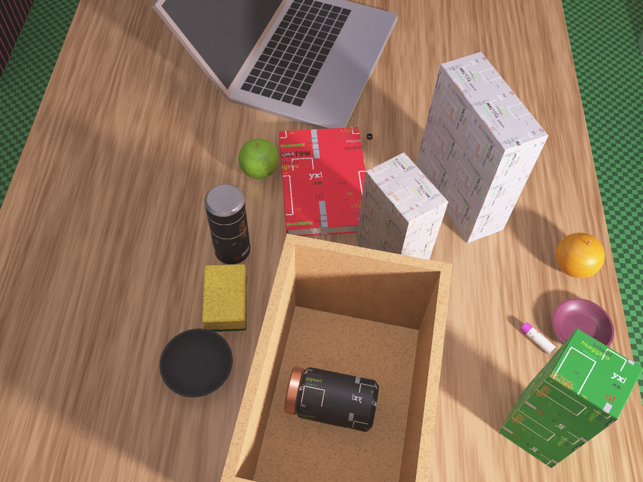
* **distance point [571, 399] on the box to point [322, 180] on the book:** 0.5 meters.
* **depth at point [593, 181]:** 1.073 meters.
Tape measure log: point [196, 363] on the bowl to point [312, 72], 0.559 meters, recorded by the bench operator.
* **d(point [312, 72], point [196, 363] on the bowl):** 0.559 meters.
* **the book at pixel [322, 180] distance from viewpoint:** 1.033 meters.
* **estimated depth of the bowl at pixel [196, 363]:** 0.887 meters.
